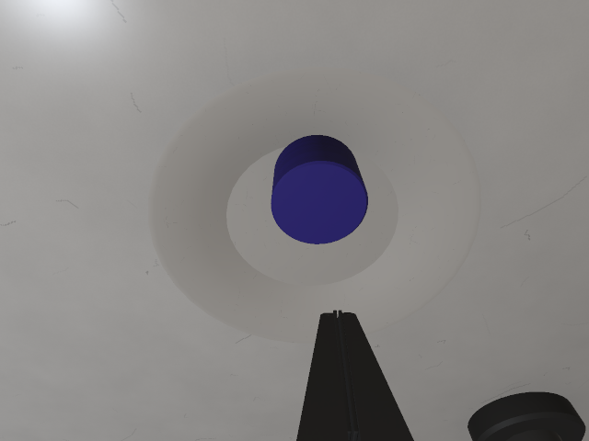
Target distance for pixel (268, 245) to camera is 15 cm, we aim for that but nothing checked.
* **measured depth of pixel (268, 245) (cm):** 20.5
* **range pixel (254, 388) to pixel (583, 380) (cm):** 26.9
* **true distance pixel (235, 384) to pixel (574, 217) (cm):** 26.4
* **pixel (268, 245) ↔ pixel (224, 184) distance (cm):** 4.7
